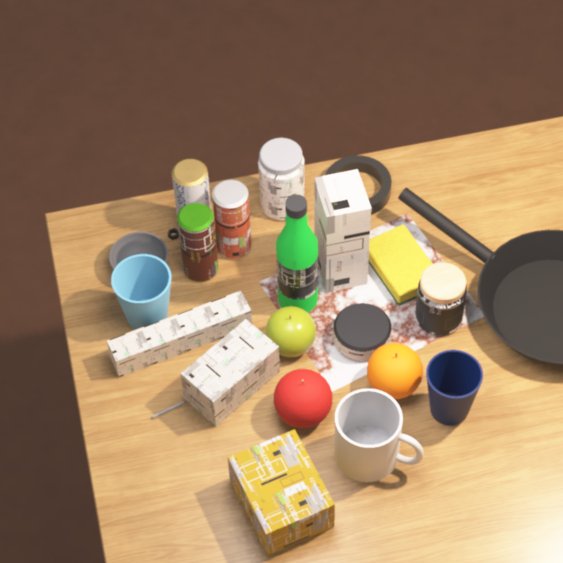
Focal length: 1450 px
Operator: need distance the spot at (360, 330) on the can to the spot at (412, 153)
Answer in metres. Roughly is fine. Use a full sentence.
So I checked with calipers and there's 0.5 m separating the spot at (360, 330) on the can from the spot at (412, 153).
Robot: The spot at (360, 330) on the can and the spot at (412, 153) are 0.5 m apart.
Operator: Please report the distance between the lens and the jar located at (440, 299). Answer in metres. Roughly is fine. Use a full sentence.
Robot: The z-distance from the camera to the jar located at (440, 299) is 2.7 m.
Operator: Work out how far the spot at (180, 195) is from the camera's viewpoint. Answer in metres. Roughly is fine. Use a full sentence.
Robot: The scene depth at the spot at (180, 195) is 2.9 m.
